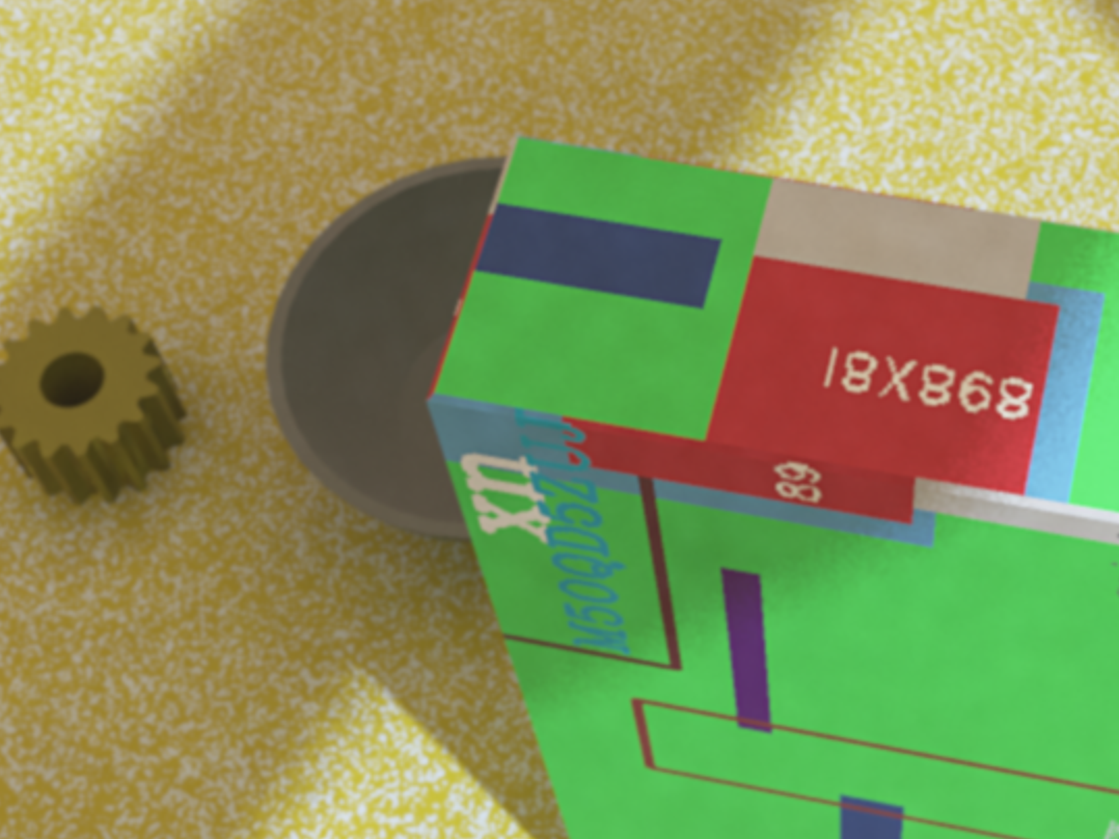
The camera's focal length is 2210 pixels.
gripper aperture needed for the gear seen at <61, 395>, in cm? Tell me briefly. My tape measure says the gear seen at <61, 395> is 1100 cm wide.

That 1100 cm doesn't fit this picture. I'd estimate 3.4 cm.

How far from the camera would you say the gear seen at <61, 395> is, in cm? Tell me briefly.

It's roughly 45.5 cm from the lens.

